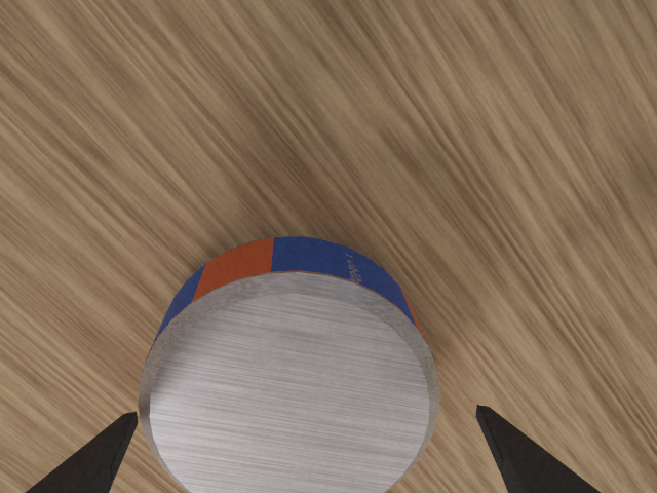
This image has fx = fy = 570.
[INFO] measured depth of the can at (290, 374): 5.9 in
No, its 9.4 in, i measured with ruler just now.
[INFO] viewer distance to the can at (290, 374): 9.4 in
